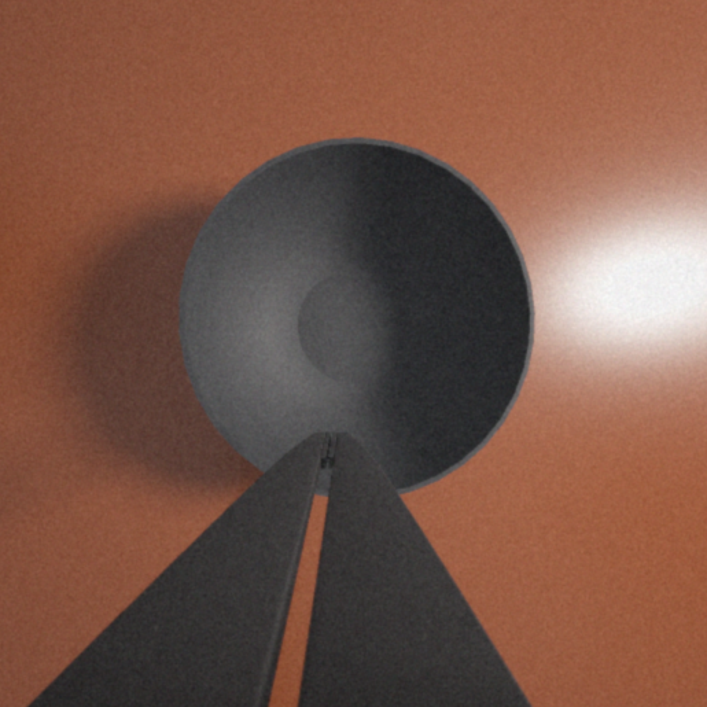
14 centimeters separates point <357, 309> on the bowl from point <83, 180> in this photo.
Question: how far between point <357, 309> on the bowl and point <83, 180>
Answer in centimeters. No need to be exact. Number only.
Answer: 14

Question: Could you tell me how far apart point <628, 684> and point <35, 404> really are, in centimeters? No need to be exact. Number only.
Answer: 37

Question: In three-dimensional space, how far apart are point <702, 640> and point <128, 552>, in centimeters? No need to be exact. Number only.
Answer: 35

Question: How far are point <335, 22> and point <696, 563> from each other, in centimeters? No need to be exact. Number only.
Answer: 38

